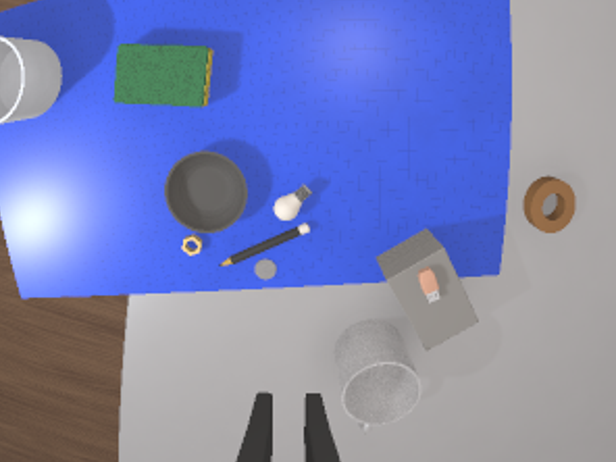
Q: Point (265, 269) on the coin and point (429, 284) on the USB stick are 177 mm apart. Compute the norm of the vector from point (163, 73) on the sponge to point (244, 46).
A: 84 mm
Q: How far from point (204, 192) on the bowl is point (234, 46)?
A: 152 mm
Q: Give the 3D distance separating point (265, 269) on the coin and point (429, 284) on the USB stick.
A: 177 mm
